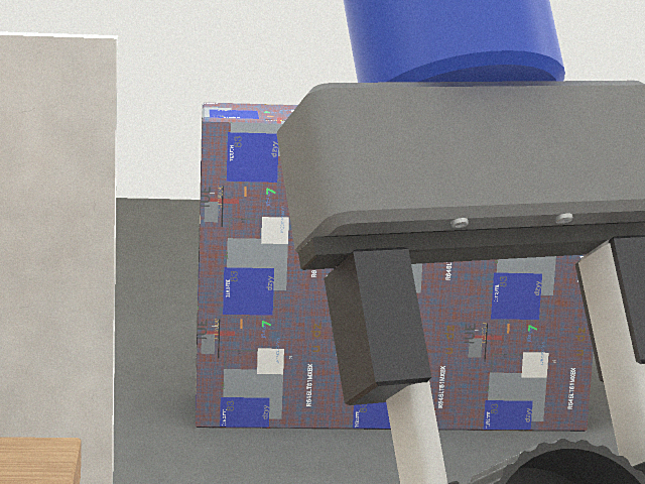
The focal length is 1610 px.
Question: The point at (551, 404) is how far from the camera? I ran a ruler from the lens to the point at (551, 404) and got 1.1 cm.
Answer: I think there's been a mix-up: it looks like 330.4 cm, not 1.1 cm.

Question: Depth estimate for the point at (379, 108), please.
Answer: 45.6 cm

